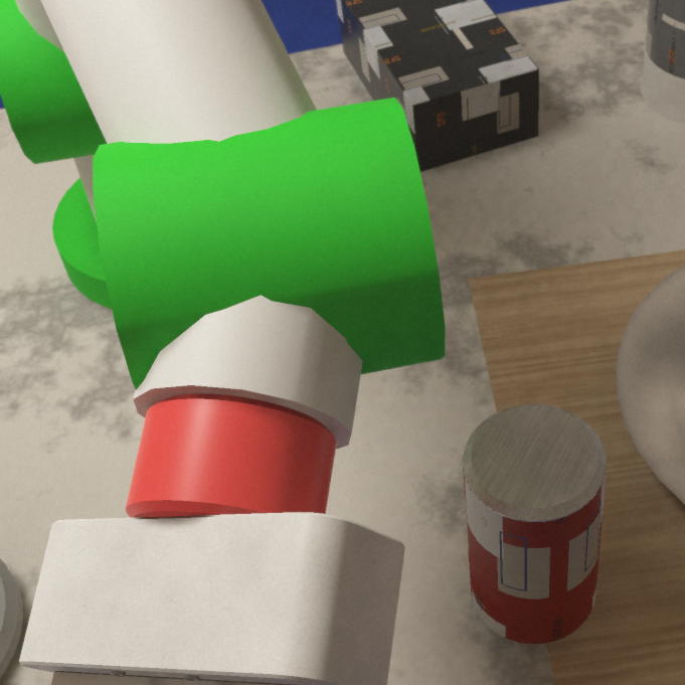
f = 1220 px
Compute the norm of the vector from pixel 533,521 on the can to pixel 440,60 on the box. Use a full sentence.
Measured in 3D, the distance from pixel 533,521 on the can to pixel 440,60 on the box is 17 inches.
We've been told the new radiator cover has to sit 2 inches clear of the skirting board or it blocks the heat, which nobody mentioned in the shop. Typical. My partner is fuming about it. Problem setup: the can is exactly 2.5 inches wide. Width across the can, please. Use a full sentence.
Width-wise, the can comes in at 2.5 inches.
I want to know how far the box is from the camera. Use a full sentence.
The distance from the camera to the box is 34.7 inches.
